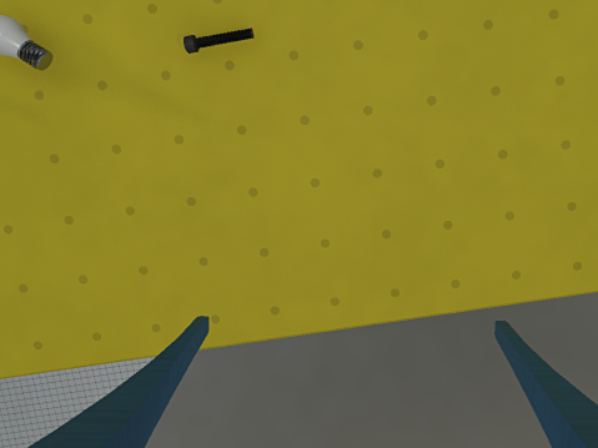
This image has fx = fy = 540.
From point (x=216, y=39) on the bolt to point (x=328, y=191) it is 0.1 metres.
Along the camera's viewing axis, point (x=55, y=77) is 0.31 metres out.
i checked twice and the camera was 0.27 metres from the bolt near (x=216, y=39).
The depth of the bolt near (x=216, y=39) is 0.27 metres.
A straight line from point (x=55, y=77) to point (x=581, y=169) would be 0.28 metres long.
